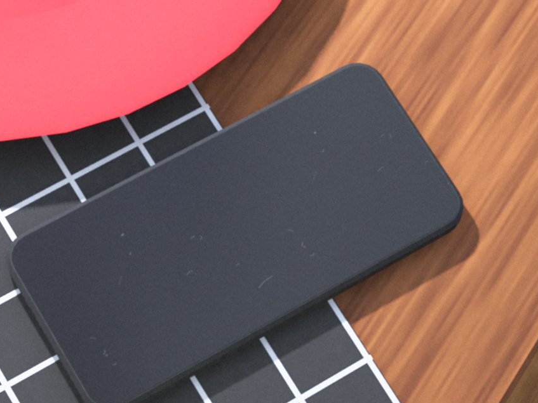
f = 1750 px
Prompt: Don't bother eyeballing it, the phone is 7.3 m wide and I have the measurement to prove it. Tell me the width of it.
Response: I think there's been a mix-up: it looks like 7.3 centimeters, not 7.3 m.

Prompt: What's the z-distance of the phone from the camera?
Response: around 60.5 centimeters

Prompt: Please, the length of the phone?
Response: around 14.9 centimeters

